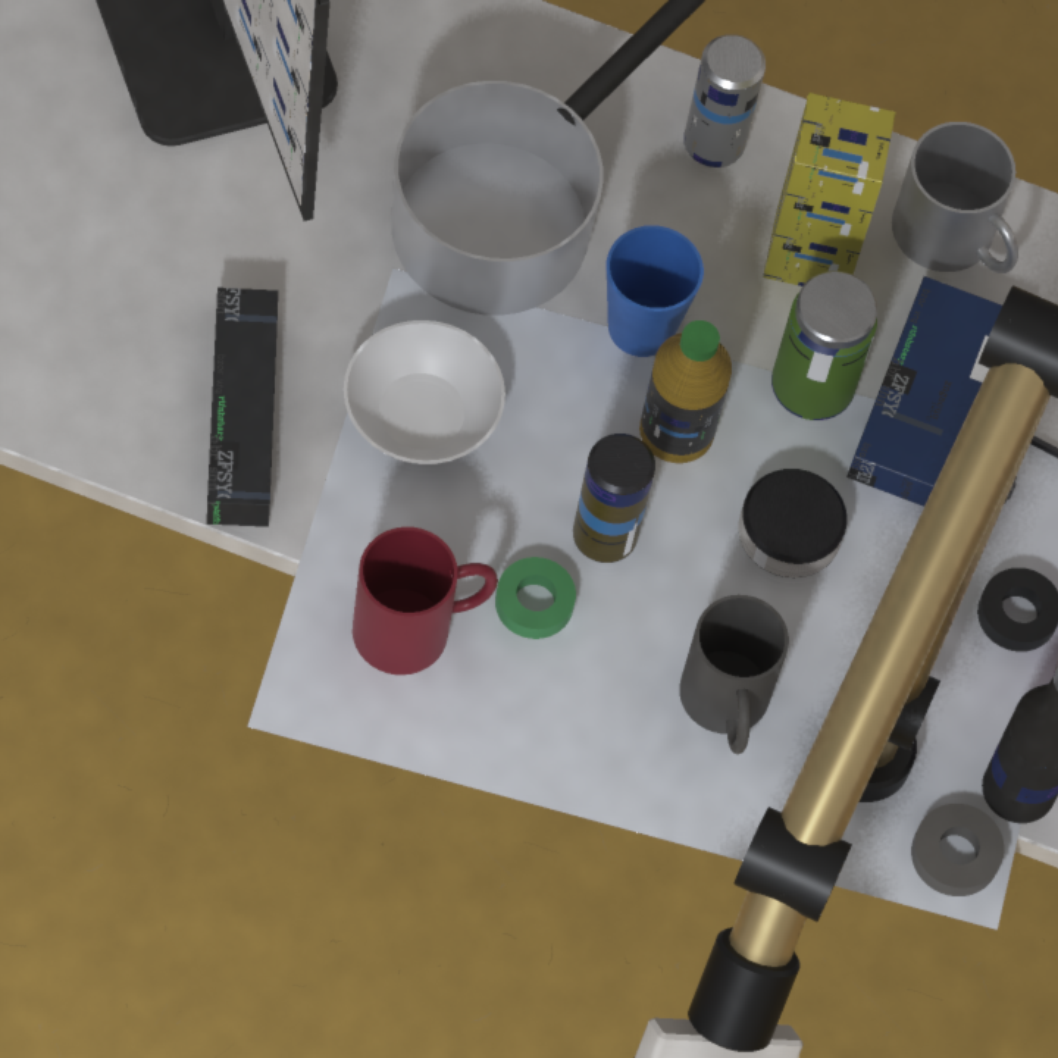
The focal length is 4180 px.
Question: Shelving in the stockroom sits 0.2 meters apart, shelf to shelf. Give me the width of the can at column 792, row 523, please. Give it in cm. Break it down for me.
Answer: Depth ~ 335.6 cm
Opposite edges: (742, 506), (841, 539)
Size in the image = sqrt((841 - 742)**2 + (539 - 506)**2) = 104 px
Physical size = depth * size in the image / focal length = 335.6 * 104 / 4180 = 8.3 cm
